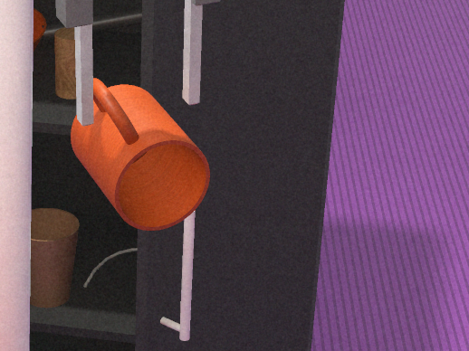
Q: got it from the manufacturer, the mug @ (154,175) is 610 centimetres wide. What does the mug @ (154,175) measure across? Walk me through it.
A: 610 centimetres can't be right, so I'll go by the picture.
Depth ≈ 98.5 cm
Edge pixels: (98, 185), (172, 119)
Size in pixels = √((172 − 98)² + (185 − 119)²) = 99 px
Focal length ≈ 1430 px
True size = depth × size in pixels ÷ focal length = 98.5 × 99 ÷ 1430 = 6.8 cm
